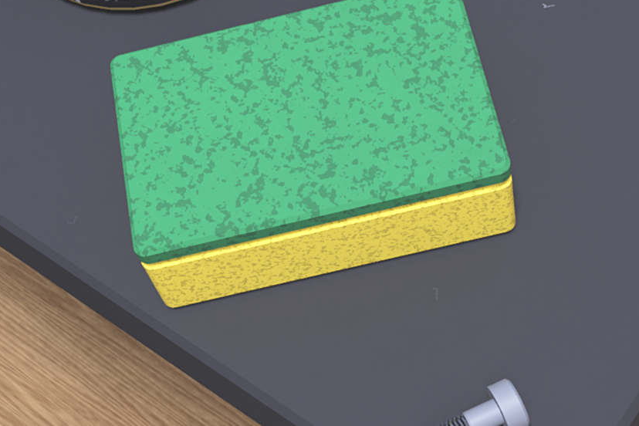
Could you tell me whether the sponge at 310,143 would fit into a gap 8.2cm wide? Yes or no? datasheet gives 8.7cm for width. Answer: no
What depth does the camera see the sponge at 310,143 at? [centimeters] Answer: 34.6cm
